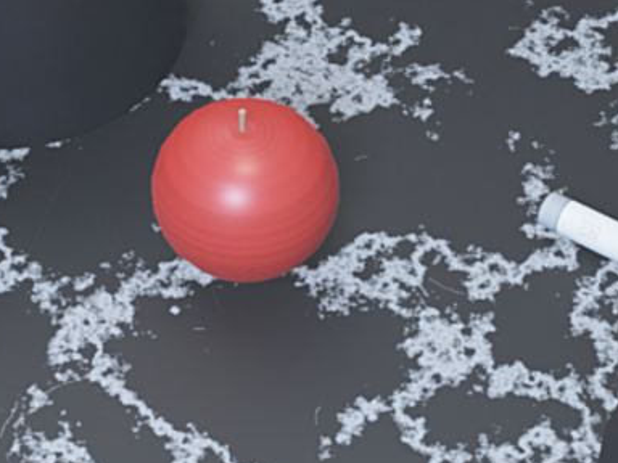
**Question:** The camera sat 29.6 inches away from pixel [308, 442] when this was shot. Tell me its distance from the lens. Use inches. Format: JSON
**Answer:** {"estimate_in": 29.6}

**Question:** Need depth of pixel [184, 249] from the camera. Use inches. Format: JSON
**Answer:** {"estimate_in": 30.5}

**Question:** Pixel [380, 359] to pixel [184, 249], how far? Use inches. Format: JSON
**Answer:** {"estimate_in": 3.6}

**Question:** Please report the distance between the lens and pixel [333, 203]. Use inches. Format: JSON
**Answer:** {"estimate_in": 30.7}

